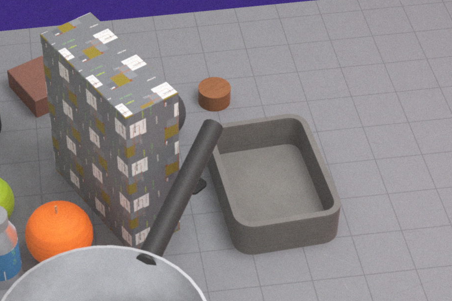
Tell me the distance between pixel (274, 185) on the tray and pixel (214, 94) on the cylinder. 0.15m.
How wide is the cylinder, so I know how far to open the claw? 0.04m.
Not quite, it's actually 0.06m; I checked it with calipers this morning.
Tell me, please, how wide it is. 0.06m.
